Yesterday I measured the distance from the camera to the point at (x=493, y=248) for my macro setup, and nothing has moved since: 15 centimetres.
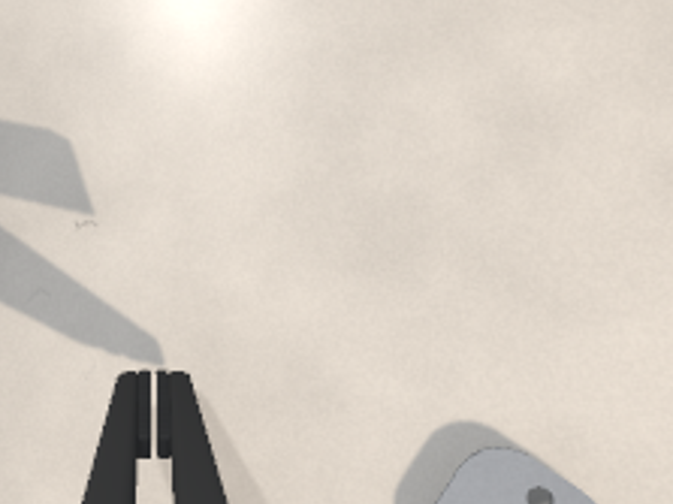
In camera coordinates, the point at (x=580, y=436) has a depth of 14.3 centimetres.
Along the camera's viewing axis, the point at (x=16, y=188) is 16.3 centimetres out.
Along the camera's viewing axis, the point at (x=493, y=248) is 15 centimetres out.
